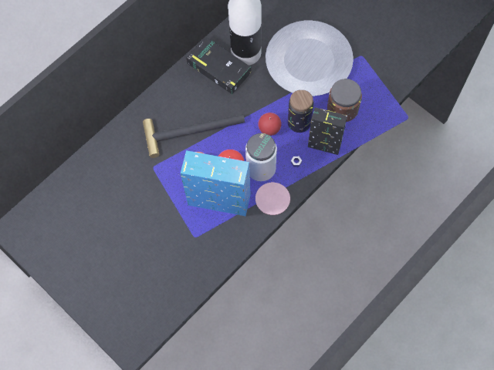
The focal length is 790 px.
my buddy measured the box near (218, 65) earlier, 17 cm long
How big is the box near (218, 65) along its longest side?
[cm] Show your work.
Actual size = 17.0 cm (your figure)
No estimate is needed, so the answer is 17.0 cm.
